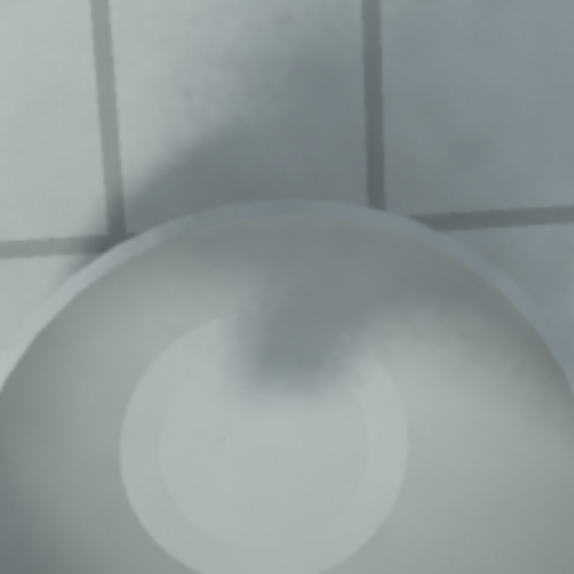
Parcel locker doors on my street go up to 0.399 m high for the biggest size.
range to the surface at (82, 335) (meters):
0.194
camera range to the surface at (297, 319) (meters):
0.219
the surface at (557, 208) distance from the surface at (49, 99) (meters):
0.118
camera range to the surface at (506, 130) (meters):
0.222
